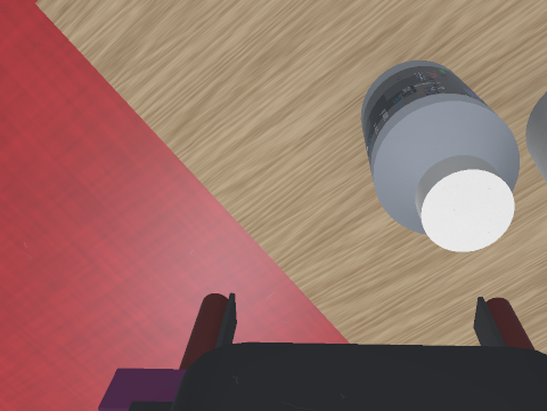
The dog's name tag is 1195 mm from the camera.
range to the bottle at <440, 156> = 182 mm
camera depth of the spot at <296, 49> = 267 mm
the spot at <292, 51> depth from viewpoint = 267 mm
